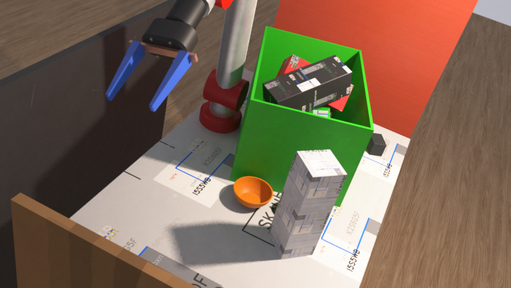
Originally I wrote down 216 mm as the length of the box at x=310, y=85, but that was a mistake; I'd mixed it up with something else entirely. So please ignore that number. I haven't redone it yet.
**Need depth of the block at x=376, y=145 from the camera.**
1353 mm

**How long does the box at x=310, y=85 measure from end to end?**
192 mm

